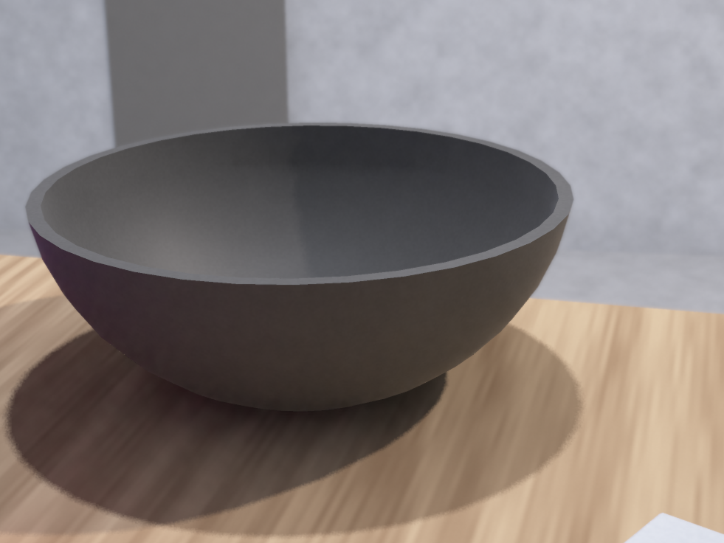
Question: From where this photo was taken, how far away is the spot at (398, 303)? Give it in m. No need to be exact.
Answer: 0.24 metres.

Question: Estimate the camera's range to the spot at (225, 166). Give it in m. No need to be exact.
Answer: 0.33 metres.

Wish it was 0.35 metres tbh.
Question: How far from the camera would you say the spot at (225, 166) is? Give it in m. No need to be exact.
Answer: 0.33 metres.

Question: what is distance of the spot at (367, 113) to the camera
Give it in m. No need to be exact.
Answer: 2.64 metres.

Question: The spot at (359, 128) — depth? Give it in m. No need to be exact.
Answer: 0.33 metres.

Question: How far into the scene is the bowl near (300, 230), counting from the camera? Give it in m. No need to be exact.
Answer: 0.33 metres.

